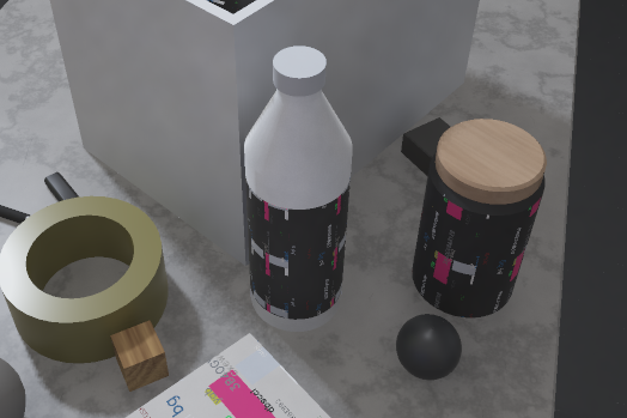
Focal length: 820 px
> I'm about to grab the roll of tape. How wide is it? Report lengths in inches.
4.3in
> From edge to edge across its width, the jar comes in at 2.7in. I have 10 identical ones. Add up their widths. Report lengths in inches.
27in
